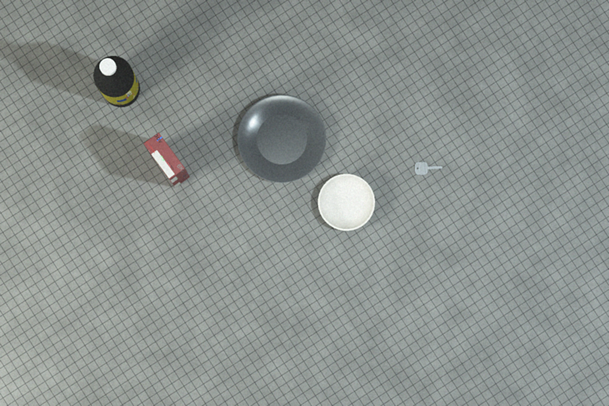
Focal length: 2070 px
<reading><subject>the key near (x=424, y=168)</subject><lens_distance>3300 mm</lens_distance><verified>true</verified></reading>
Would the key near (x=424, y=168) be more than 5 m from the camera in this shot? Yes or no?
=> no
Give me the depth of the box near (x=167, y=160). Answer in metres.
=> 3.16 m
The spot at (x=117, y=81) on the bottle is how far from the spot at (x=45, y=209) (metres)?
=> 0.28 m
